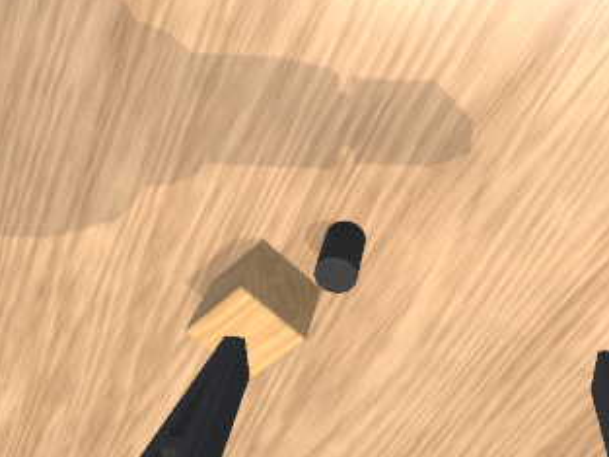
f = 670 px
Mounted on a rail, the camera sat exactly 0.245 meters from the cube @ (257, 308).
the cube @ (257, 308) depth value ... 0.245 meters.
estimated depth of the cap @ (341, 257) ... 0.236 meters.
